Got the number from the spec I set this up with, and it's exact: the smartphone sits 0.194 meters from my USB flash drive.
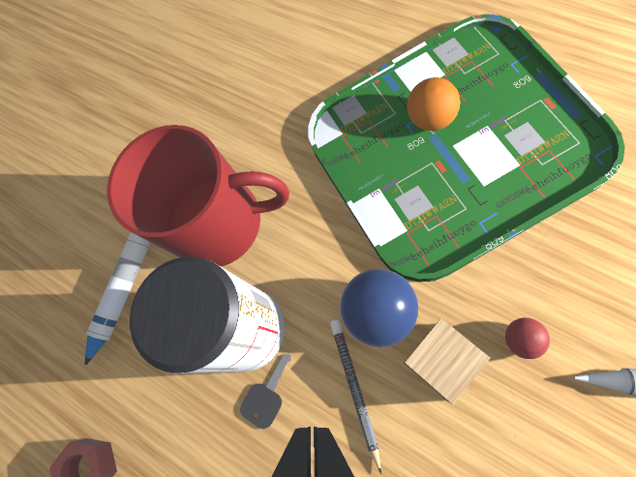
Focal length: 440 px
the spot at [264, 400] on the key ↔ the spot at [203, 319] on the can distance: 0.129 meters
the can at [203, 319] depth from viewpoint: 0.243 meters
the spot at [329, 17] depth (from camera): 0.438 meters
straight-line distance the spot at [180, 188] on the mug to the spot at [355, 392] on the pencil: 0.228 meters
